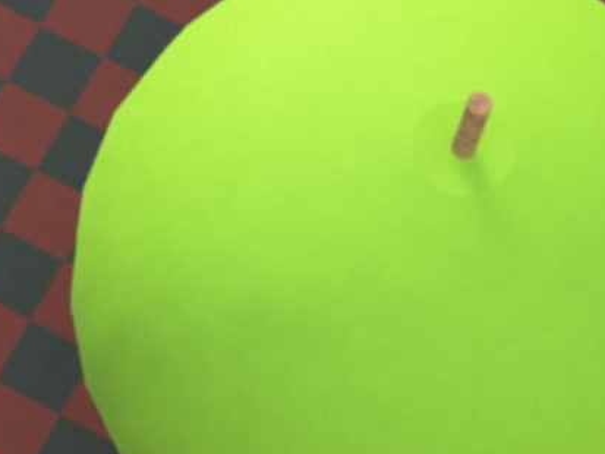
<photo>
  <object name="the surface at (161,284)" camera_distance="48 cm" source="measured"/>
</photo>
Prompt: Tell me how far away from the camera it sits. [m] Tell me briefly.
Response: Based on your figure, 0.48 meters.

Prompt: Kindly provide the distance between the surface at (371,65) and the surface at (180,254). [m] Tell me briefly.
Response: It comes to 0.036 meters.

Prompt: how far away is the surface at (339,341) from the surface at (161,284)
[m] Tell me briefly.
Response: Straight line: 0.027 meters.

